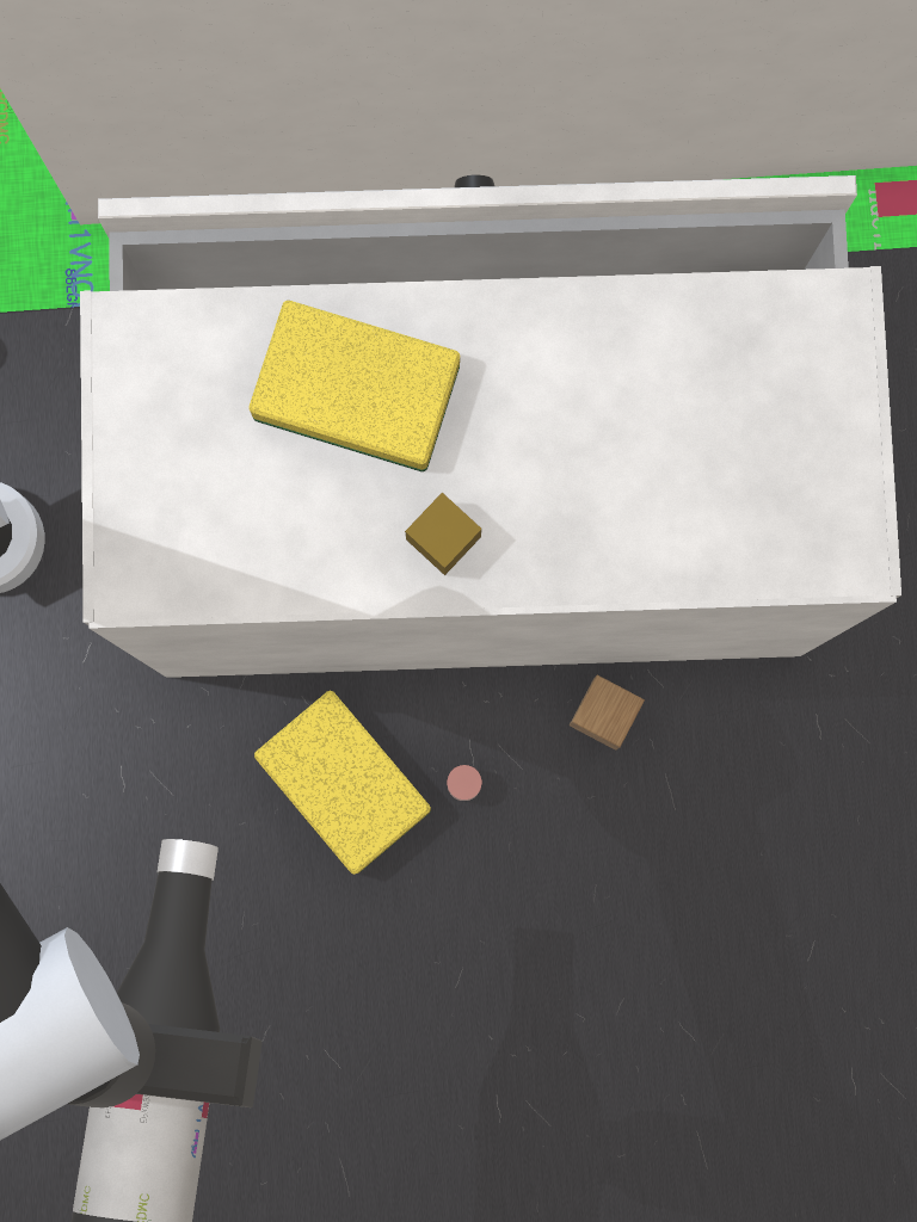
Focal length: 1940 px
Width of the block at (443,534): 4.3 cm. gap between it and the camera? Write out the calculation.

Physical size = 4.3 cm (your figure)
Opposite edges: (421, 513), (465, 554)
Apparent size = √((465 - 421)² + (554 - 513)²) = 60 px
Distance from the camera = focal length · physical size / apparent size = 1940 · 4.3 / 60 = 139.0 cm
